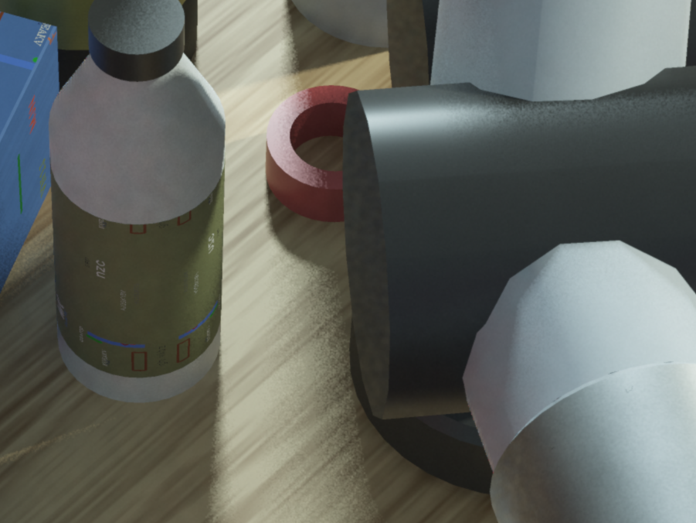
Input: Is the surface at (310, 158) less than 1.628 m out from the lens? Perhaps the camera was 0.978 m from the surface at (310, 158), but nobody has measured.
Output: Yes
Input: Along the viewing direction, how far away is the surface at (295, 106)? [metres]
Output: 1.207 m
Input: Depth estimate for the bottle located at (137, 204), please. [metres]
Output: 1.061 m
